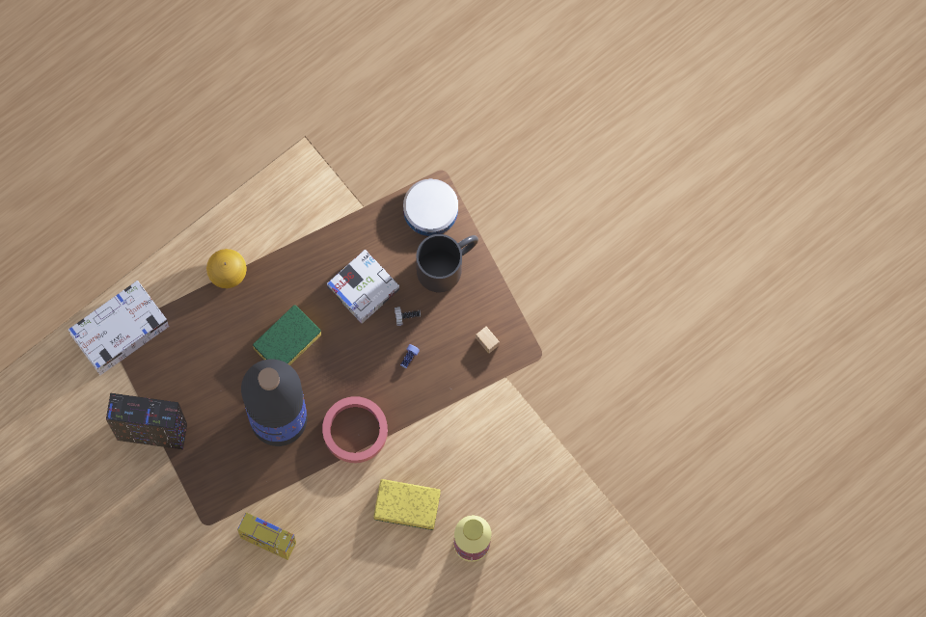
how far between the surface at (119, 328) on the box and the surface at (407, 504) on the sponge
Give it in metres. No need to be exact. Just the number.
0.5

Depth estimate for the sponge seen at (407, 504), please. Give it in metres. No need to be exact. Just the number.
4.7

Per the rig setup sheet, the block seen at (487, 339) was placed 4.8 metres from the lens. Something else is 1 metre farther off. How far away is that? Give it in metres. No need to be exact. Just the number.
5.8

